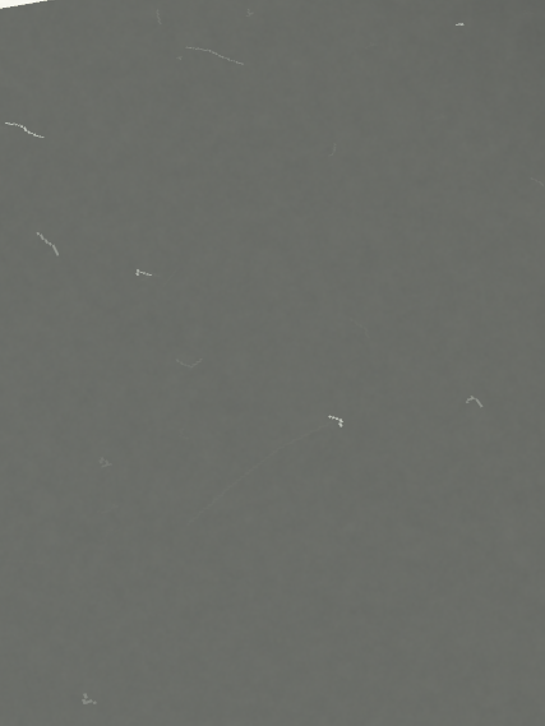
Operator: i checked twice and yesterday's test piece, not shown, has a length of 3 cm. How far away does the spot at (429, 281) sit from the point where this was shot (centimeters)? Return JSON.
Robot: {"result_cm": 24.2}
